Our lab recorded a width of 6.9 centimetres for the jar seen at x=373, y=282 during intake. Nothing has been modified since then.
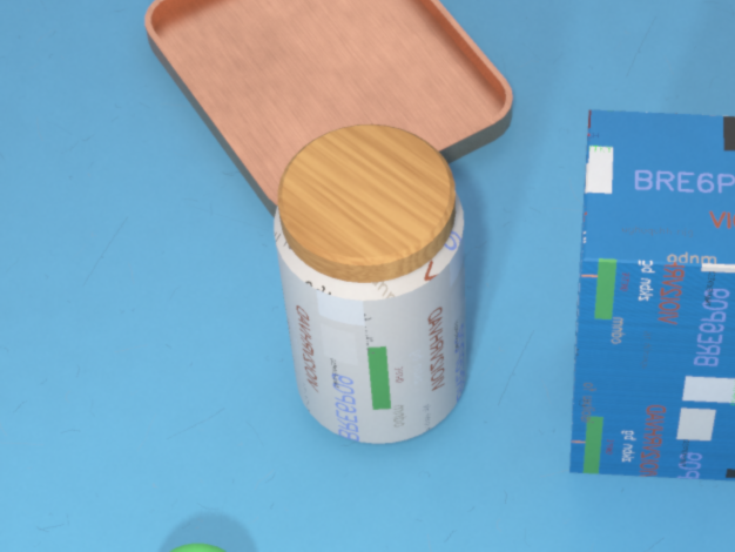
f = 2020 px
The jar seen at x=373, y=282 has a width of 6.9 centimetres.
